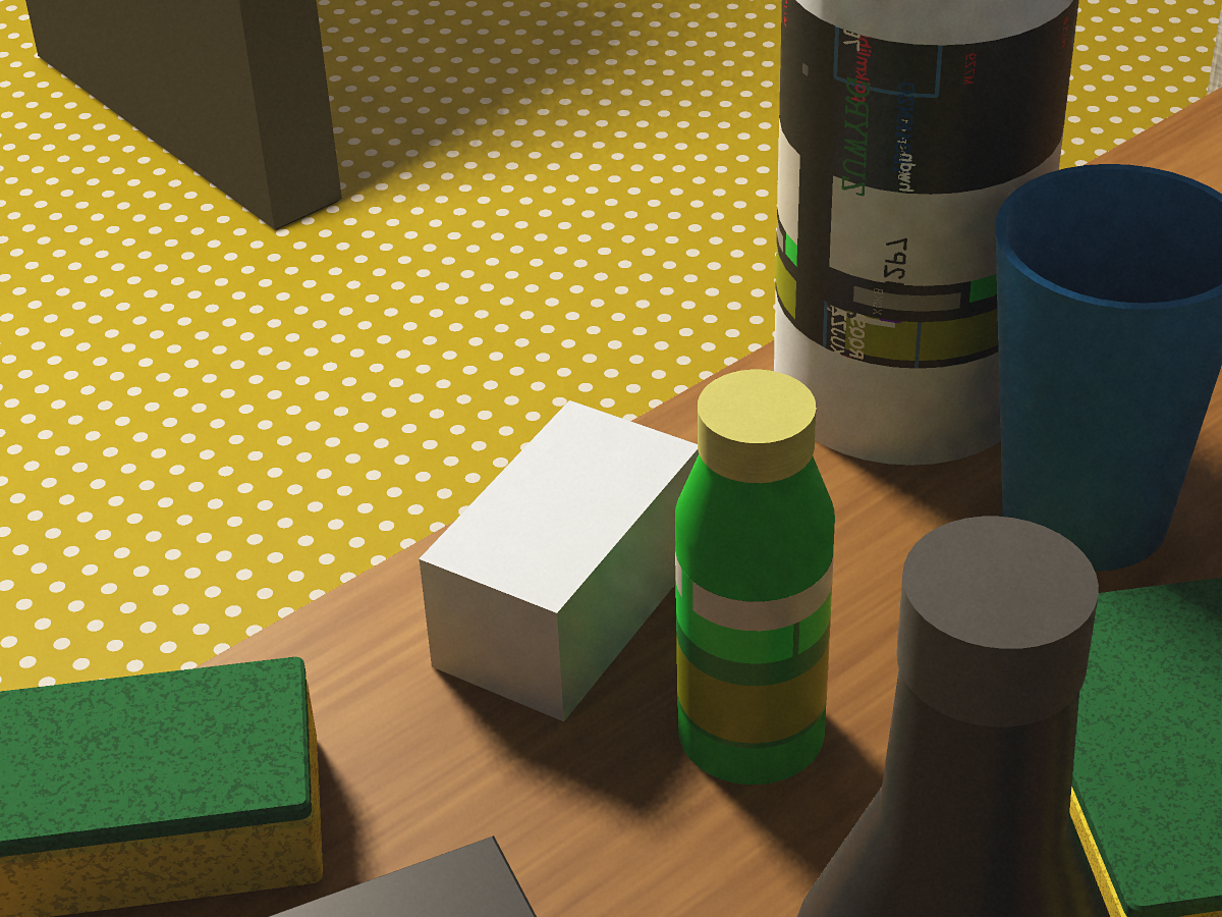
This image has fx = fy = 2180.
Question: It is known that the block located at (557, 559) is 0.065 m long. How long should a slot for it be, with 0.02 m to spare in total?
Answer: It works out to 0.085 m.

